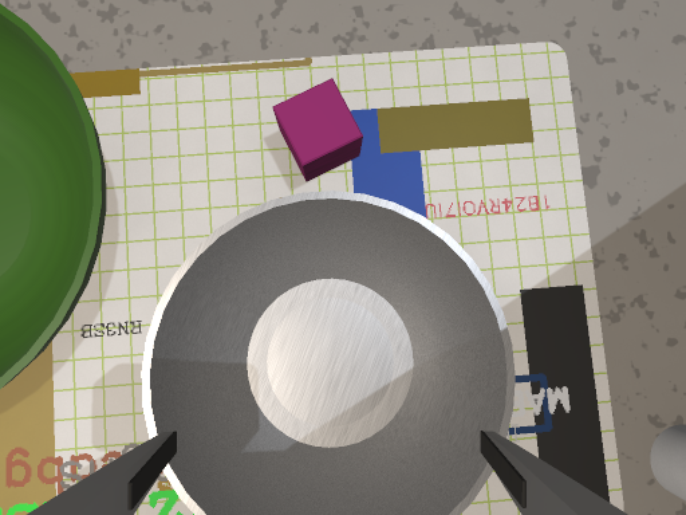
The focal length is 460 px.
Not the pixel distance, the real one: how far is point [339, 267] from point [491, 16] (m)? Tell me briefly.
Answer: The direct distance between point [339, 267] and point [491, 16] works out to 0.144 m.
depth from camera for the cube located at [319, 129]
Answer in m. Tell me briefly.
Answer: The cube located at [319, 129] sits 0.19 m from the camera.
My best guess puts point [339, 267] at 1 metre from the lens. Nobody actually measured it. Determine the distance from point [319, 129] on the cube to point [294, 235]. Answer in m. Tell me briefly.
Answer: A straight line from point [319, 129] on the cube to point [294, 235] would be 0.045 m long.
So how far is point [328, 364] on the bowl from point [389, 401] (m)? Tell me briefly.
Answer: From point [328, 364] on the bowl to point [389, 401] it is 0.031 m.
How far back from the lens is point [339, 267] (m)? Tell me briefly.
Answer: Measured from the camera, point [339, 267] is 0.205 m away.
